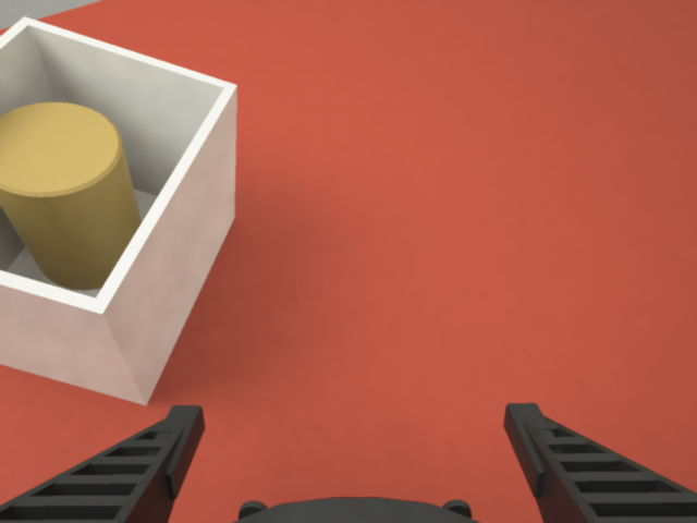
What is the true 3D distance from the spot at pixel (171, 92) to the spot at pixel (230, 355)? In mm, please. 108 millimeters
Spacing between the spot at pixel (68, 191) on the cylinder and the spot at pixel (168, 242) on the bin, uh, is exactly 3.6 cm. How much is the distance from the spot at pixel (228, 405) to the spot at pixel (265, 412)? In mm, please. 15 millimeters
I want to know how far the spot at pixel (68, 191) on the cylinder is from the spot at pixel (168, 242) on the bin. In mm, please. 36 millimeters
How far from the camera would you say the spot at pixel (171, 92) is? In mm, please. 180 millimeters
